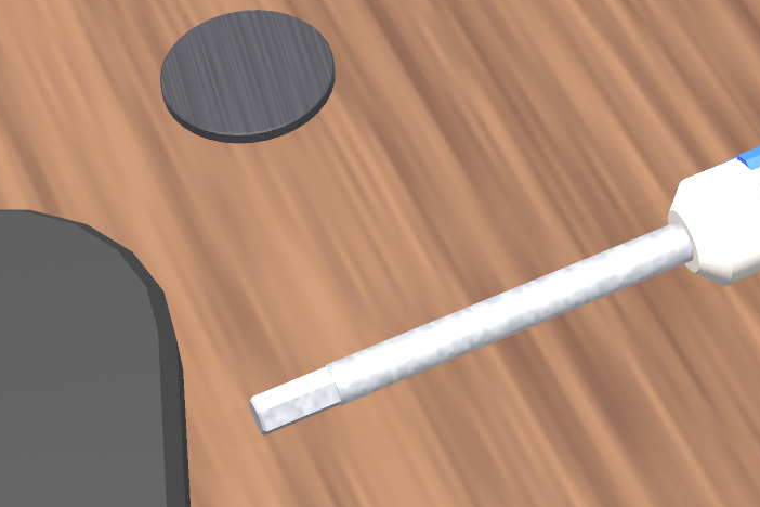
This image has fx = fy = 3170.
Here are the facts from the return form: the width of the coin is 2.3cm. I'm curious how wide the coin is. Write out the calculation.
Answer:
True span = 2.3 cm, as given
There's nothing to calculate: the width is 2.3 cm.
